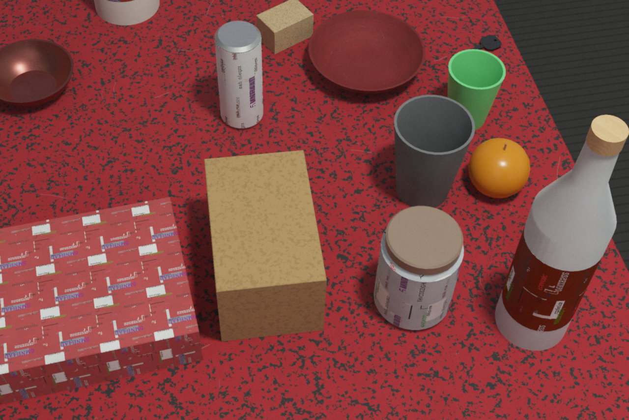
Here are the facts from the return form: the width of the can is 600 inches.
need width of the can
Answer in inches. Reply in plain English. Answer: It looks closer to 2 inches, so I'd double-check that 600 inches.
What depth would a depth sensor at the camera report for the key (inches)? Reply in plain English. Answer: Somewhere near 48.6 inches.
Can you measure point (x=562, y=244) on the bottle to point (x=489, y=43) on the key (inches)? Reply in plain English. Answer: I get 19.5 inches.
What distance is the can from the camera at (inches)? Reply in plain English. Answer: That's 41.5 inches.
